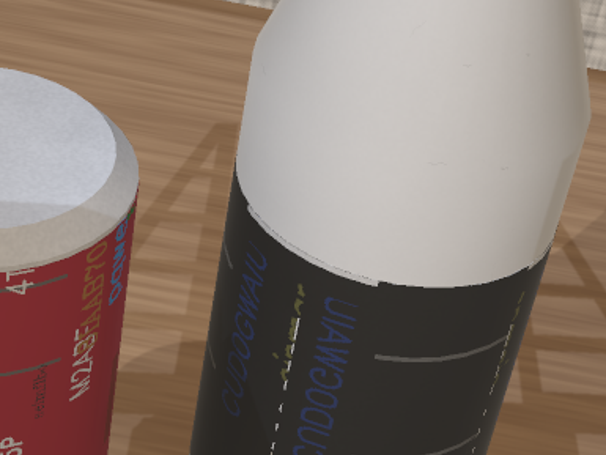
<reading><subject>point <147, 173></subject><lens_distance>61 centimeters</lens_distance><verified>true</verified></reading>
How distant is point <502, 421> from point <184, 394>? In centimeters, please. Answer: roughly 10.7 cm
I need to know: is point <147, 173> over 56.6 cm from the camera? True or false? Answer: true
